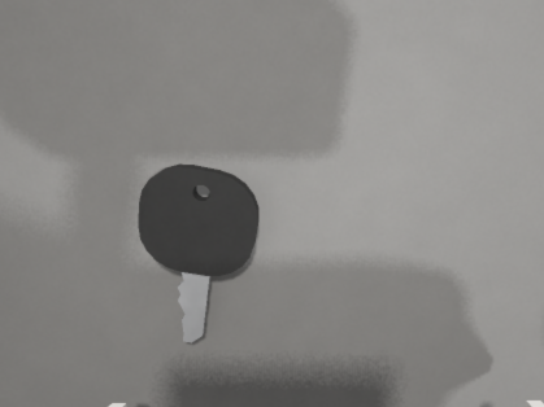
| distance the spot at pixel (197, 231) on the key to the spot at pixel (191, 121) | 26 millimeters |
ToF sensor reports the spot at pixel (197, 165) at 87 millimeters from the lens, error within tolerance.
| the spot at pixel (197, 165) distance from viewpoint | 87 millimeters |
